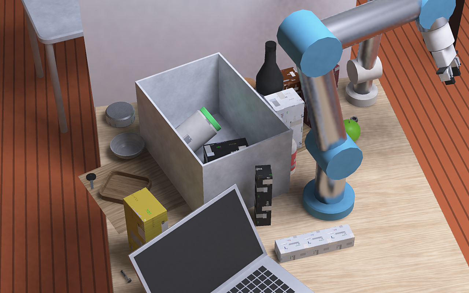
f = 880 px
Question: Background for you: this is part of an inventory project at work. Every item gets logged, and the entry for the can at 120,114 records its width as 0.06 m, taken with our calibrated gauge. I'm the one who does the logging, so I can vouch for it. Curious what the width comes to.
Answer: 0.06 m

